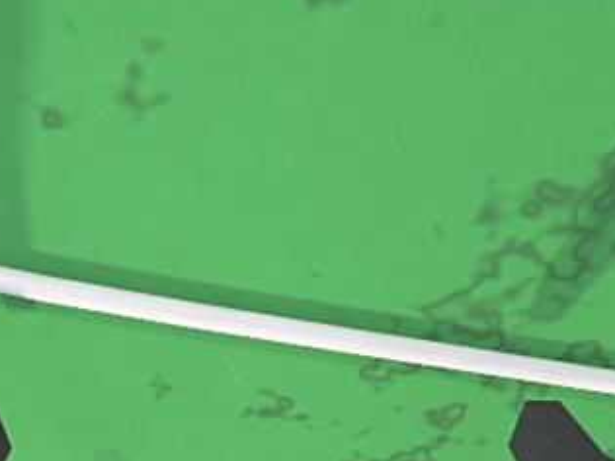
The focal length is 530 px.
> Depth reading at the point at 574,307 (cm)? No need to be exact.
12 centimeters.
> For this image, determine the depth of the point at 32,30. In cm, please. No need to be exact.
8 centimeters.
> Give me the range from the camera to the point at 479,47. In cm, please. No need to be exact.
9 centimeters.
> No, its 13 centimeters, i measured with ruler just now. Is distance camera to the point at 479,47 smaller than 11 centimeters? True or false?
False.
